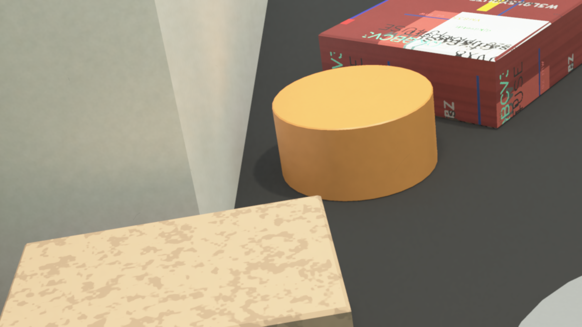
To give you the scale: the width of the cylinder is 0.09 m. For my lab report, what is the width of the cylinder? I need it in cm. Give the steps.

Real span ≈ 9.0 cm (from the question)
So the width is 9.0 cm.
